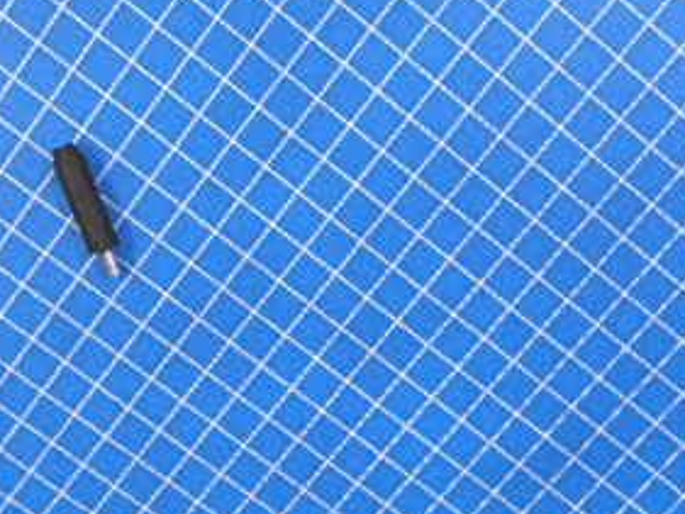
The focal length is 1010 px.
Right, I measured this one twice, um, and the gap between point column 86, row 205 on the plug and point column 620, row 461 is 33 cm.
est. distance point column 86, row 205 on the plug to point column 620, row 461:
33 cm
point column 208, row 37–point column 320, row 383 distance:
19 cm
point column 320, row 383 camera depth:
56 cm
